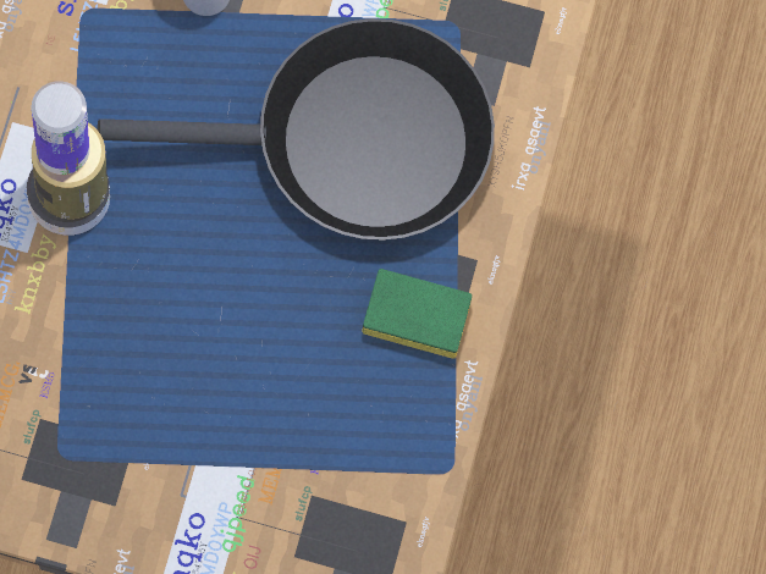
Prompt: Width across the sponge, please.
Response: About 0.2 ft

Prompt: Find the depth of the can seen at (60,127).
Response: About 11.8 ft

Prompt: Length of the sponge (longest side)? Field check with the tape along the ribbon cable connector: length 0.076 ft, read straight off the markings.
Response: About 0.3 ft

